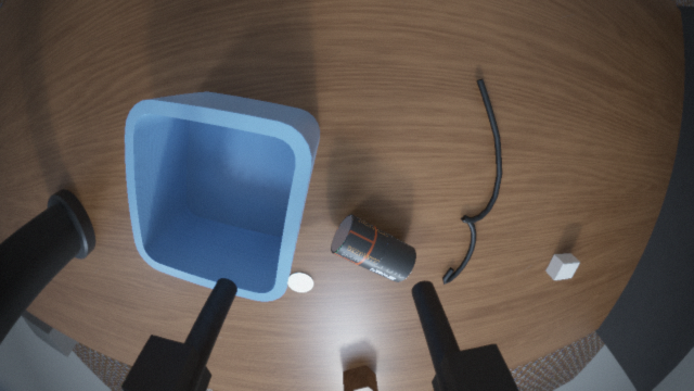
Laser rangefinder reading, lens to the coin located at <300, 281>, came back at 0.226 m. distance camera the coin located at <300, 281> The z-distance from the camera to the coin located at <300, 281> is 0.226 m.
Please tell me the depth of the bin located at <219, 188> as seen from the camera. In camera coordinates, the bin located at <219, 188> has a depth of 0.186 m.
